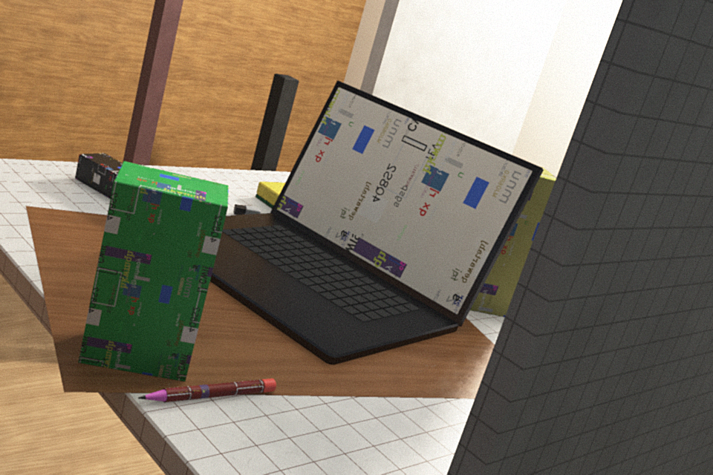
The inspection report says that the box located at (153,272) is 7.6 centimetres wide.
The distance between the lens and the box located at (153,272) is 58.6 centimetres.
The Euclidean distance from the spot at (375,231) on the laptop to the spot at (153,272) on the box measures 37.4 centimetres.
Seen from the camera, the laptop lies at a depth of 92.3 centimetres.
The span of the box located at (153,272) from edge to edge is 7.6 centimetres.
